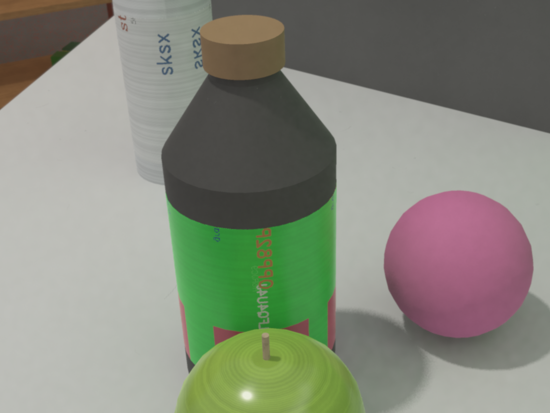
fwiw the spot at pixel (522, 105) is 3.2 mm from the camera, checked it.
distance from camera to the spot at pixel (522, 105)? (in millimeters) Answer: It looks closer to 548 mm, so I'd double-check that 3.2 mm.
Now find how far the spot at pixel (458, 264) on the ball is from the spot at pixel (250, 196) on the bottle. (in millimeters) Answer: Around 104 mm.
